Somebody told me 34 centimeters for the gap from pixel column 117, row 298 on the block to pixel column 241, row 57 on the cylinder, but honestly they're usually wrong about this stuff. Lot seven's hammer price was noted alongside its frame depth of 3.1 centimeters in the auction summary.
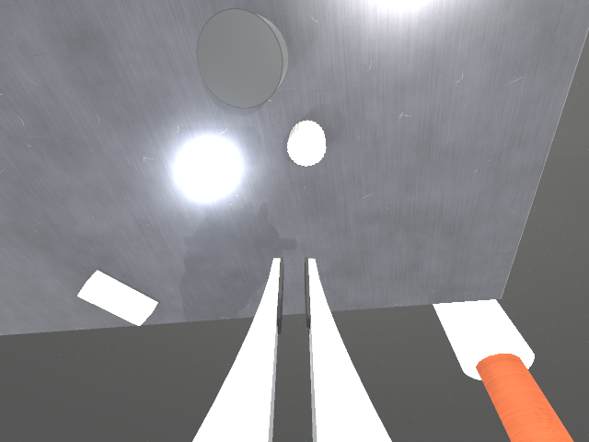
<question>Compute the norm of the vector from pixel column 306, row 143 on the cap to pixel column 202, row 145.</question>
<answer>Roughly 9.9 centimeters.</answer>
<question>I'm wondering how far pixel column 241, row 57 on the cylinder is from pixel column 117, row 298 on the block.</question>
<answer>Roughly 32.3 centimeters.</answer>
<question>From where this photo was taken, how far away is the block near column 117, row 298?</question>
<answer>Roughly 34.4 centimeters.</answer>
